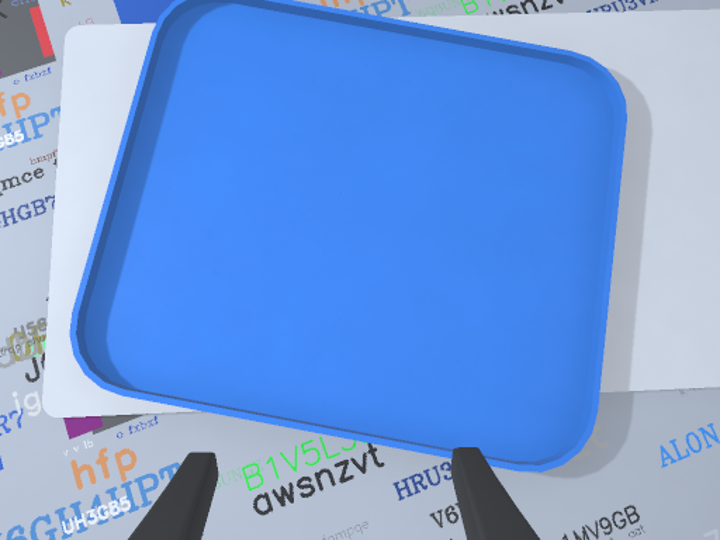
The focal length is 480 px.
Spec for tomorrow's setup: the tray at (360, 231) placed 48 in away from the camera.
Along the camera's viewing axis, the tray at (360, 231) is 11.3 in out.
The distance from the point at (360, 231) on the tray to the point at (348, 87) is 3.6 in.
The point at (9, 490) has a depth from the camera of 10.4 in.
